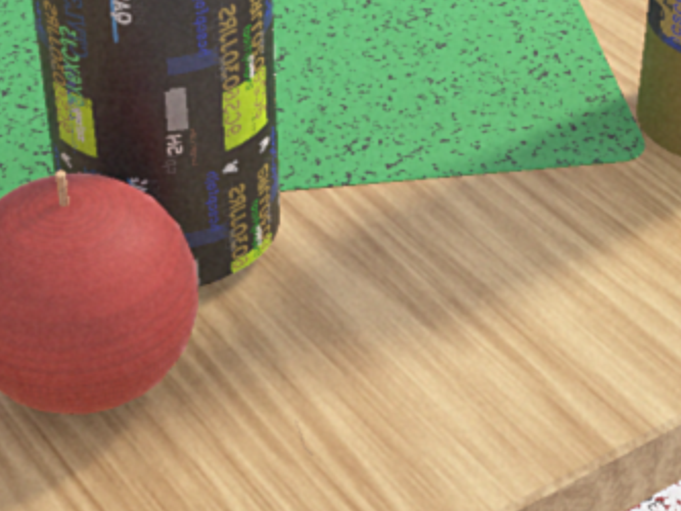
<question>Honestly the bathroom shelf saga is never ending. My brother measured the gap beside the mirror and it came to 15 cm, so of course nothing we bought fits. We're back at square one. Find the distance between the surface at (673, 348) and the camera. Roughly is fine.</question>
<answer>Seen from the camera, the surface at (673, 348) lies at a depth of 54 cm.</answer>
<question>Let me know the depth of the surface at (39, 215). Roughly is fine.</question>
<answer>The distance from the camera to the surface at (39, 215) is 49 cm.</answer>
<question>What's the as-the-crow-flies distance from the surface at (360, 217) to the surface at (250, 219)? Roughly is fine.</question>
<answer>The Euclidean distance from the surface at (360, 217) to the surface at (250, 219) measures 5 cm.</answer>
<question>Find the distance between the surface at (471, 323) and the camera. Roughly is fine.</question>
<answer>In camera coordinates, the surface at (471, 323) has a depth of 55 cm.</answer>
